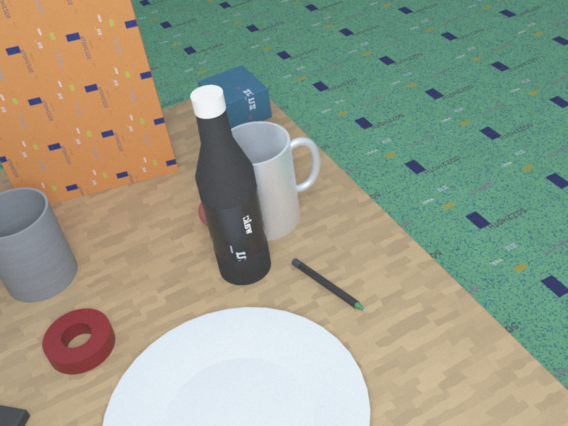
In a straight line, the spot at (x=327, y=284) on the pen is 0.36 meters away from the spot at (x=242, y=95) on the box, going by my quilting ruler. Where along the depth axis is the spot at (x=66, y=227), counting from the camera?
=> Along the camera's viewing axis, the spot at (x=66, y=227) is 0.9 meters out.
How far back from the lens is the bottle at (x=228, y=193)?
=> In camera coordinates, the bottle at (x=228, y=193) has a depth of 0.69 meters.
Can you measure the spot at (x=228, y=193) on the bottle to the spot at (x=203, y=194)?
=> In the real scene, the spot at (x=228, y=193) on the bottle and the spot at (x=203, y=194) are separated by 0.03 meters, point to point.
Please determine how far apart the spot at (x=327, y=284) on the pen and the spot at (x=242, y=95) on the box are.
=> In the real scene, the spot at (x=327, y=284) on the pen and the spot at (x=242, y=95) on the box are separated by 0.36 meters, point to point.
